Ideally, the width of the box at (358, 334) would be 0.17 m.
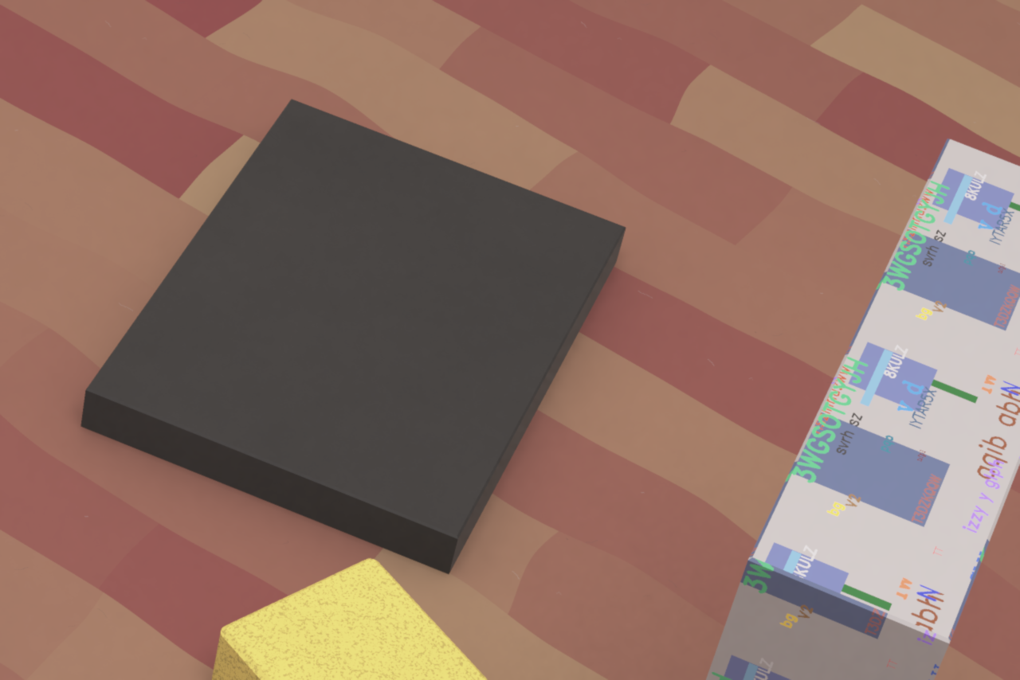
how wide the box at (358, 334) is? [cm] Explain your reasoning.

Depth: about 124.6 cm
Endpoints: (180, 257), (540, 402)
Span in pixels = sqrt((540 - 180)^2 + (402 - 257)^2) = 388 px
Focal length: about 3210 px
Actual span = depth * span in pixels / focal length = 124.6 * 388 / 3210 = 15.1 cm
